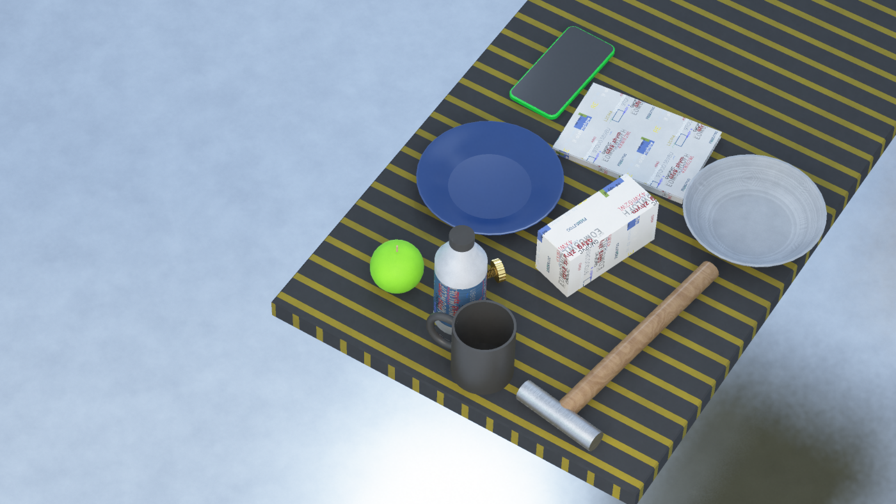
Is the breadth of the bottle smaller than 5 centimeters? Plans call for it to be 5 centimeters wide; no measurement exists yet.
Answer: No
